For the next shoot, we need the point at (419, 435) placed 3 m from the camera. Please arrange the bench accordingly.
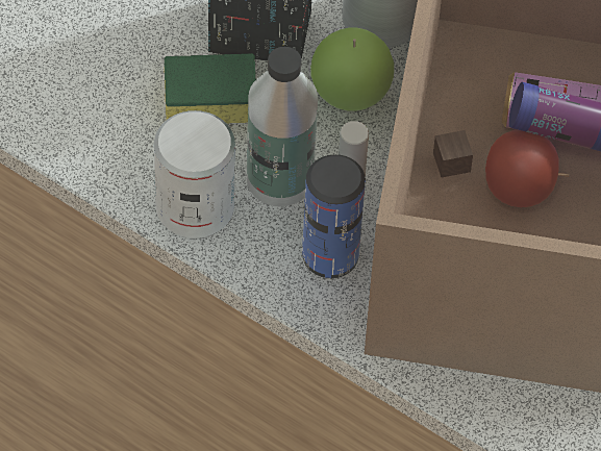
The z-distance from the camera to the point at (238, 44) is 2.8 m.
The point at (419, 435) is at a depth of 3.41 m.
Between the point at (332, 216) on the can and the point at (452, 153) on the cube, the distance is 0.19 m.
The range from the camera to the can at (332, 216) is 2.59 m.
